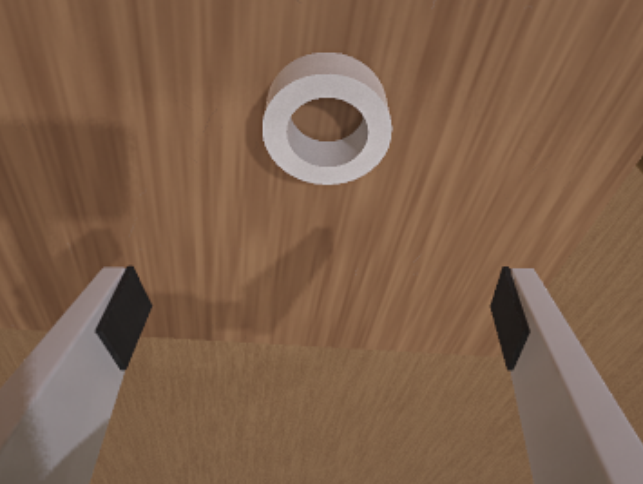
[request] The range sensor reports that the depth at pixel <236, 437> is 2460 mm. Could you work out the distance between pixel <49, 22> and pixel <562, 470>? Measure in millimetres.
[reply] 204
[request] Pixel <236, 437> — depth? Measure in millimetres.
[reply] 2460
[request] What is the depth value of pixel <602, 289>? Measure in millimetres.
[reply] 1602
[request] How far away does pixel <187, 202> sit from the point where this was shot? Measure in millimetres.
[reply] 226
